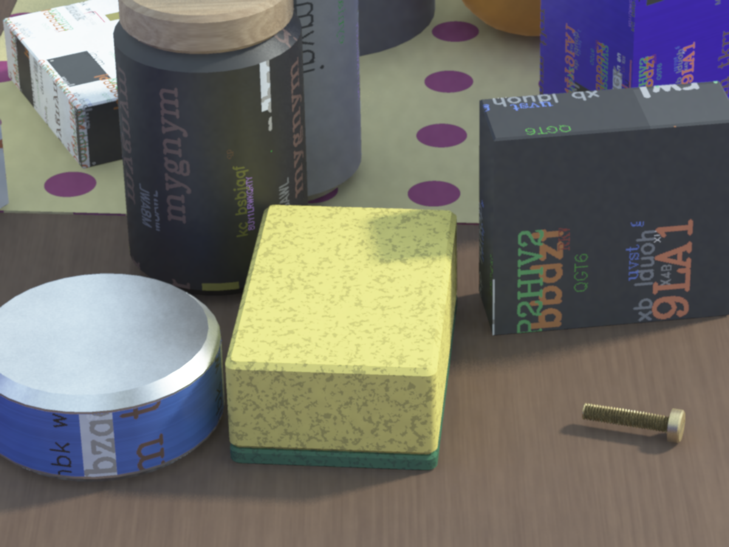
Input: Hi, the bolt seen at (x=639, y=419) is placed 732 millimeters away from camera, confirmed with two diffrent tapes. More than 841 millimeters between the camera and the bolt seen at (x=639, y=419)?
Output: no
